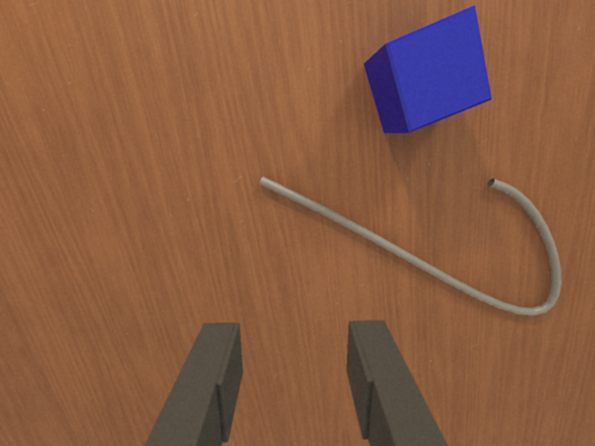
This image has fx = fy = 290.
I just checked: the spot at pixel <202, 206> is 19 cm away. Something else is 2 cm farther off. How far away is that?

21 cm.

